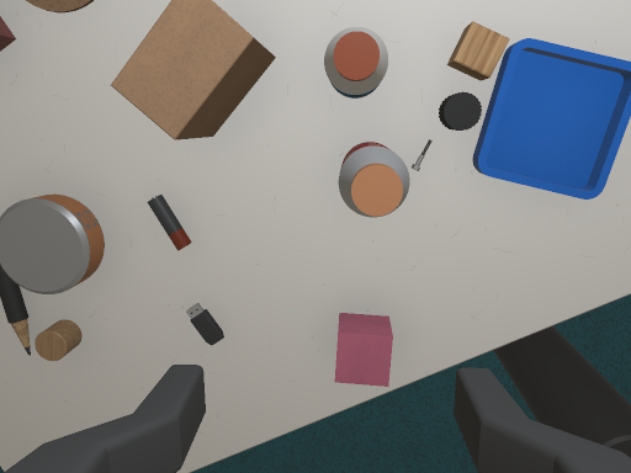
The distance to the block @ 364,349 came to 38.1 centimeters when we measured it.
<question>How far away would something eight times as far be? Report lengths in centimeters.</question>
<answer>304.8 centimeters.</answer>
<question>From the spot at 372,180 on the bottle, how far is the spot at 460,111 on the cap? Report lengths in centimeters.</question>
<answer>12.9 centimeters.</answer>
